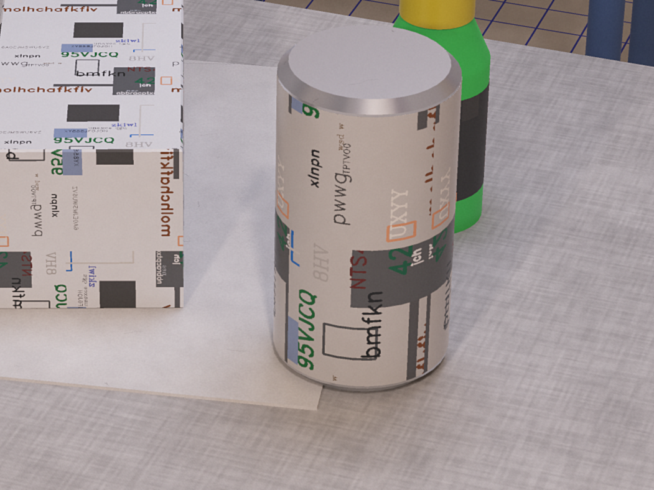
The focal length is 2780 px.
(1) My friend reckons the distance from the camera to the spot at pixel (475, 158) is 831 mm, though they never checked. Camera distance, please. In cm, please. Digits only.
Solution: 111.8
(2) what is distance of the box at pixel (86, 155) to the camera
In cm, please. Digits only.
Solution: 103.6
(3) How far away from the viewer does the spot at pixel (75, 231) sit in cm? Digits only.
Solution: 105.3
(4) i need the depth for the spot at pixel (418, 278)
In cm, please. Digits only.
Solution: 100.4
